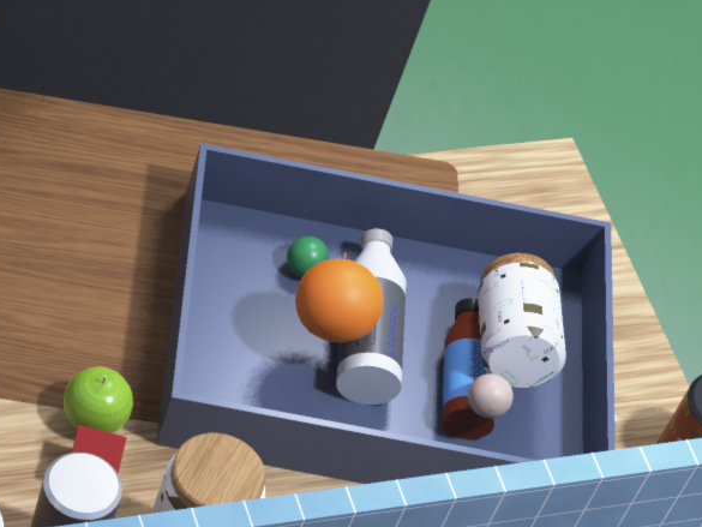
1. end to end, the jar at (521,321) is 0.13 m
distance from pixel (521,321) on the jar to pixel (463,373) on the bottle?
~0.08 m
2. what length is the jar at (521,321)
0.13 m
